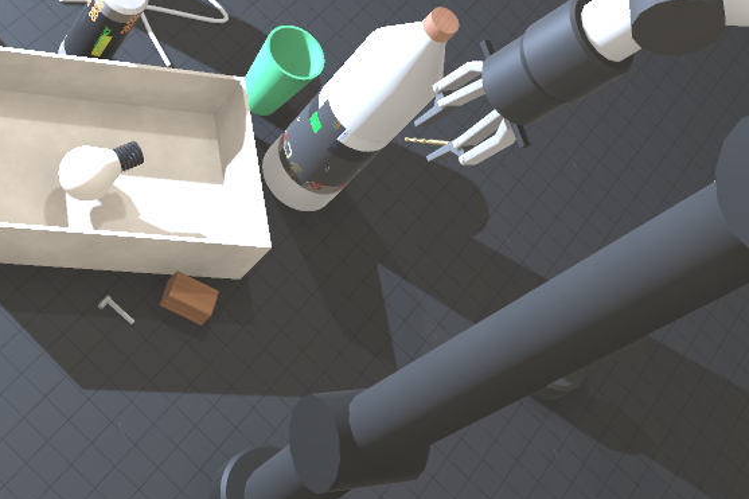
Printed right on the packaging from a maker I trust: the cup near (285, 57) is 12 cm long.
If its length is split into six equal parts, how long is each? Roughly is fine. That would be 2 cm.
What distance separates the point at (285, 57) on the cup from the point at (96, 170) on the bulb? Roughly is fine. It comes to 40 cm.
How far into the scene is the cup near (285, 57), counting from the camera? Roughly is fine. 226 cm from the camera.
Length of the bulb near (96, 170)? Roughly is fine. It's 9 cm long.
